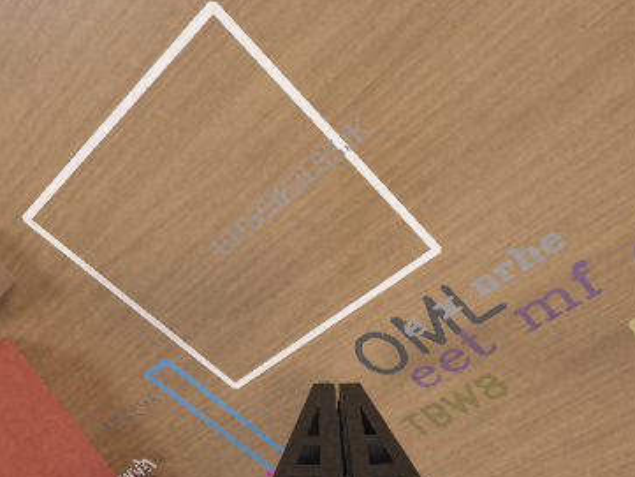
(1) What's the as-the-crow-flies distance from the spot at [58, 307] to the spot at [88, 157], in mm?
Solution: about 52 millimetres
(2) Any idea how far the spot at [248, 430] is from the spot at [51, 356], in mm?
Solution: about 68 millimetres
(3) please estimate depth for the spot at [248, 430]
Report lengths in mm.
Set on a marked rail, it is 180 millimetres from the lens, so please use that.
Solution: 180 millimetres
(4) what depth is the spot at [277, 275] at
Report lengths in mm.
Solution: about 149 millimetres
